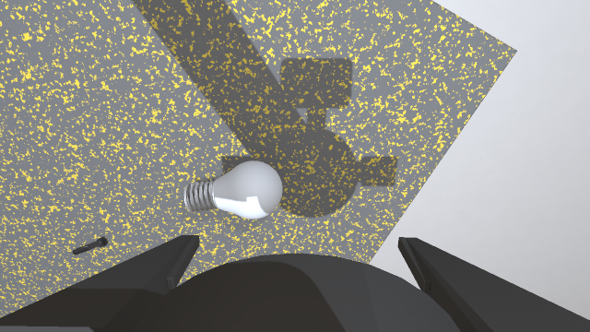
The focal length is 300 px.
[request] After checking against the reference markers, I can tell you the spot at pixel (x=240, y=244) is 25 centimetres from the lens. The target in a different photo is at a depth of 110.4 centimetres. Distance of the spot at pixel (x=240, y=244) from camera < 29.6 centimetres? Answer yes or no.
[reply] yes
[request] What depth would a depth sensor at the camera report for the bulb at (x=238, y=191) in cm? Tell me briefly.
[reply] The camera is 19.1 centimetres from the bulb at (x=238, y=191).
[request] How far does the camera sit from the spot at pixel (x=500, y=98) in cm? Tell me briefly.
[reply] It's 82.4 centimetres away.
